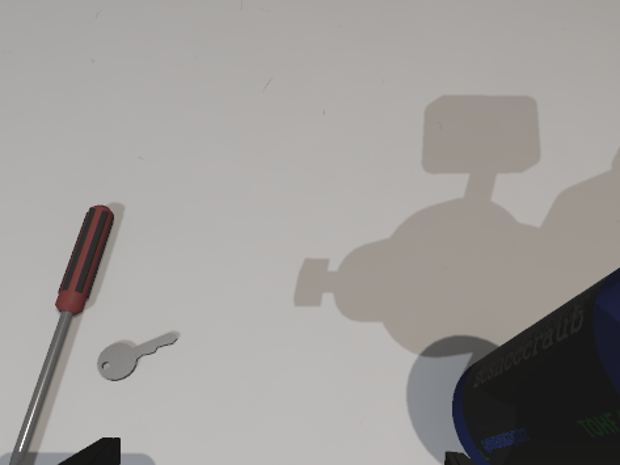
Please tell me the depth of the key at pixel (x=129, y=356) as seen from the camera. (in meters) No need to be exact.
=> 0.25 metres
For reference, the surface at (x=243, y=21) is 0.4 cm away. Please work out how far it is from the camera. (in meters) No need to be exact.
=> About 0.4 metres, going by the photo. Is 0.4 cm a typo?
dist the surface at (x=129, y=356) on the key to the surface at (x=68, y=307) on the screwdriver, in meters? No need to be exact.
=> 0.04 metres
